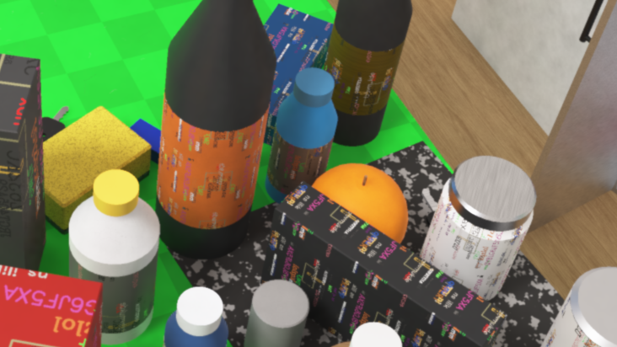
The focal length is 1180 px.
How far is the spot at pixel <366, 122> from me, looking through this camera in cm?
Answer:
approximately 100.8 cm
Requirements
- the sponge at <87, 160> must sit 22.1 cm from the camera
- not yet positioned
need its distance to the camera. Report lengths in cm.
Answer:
approximately 92.6 cm
